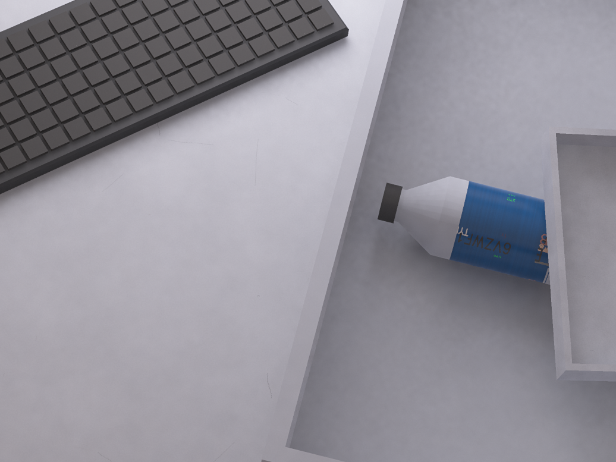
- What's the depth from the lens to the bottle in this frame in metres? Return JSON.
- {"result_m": 1.86}
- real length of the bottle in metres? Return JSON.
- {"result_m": 0.13}
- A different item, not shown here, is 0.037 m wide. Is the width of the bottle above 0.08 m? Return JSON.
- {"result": false}
